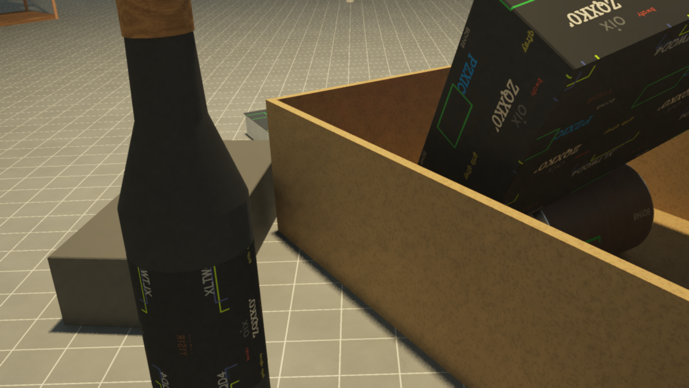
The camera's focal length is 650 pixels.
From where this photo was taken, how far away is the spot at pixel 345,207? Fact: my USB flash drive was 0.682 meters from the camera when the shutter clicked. 0.46 meters.
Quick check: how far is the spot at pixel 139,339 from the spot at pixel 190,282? 0.176 meters.
